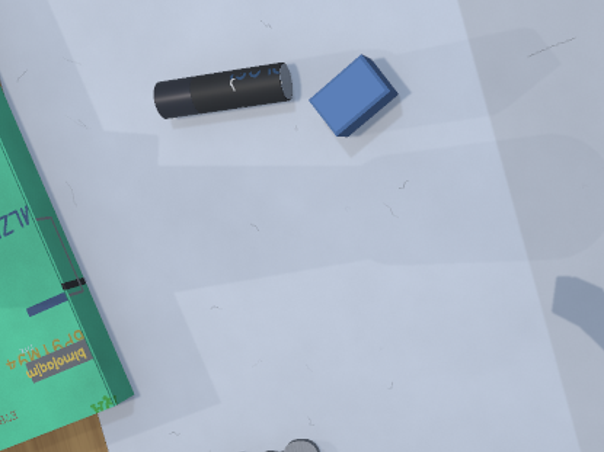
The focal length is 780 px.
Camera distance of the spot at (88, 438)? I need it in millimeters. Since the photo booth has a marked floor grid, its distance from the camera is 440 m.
I think there's been a mix-up: it looks like 436 mm, not 440 m.
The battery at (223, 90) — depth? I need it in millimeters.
approximately 373 mm
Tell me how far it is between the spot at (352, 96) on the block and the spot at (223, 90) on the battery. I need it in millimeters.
approximately 65 mm
